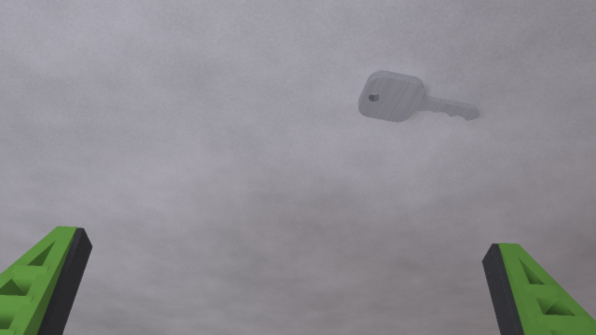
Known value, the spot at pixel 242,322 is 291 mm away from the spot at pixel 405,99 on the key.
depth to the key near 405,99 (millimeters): 213
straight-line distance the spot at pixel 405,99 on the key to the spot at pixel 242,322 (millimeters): 291
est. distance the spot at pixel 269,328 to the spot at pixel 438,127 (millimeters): 282
